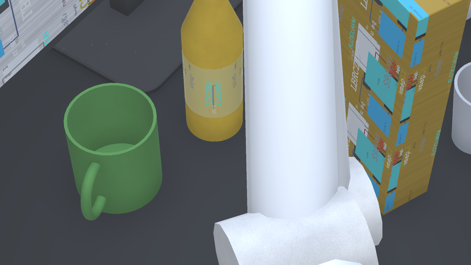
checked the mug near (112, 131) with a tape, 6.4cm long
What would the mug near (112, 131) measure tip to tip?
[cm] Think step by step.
Physical size ≈ 6.4 cm, as given
Answer: 6.4 cm
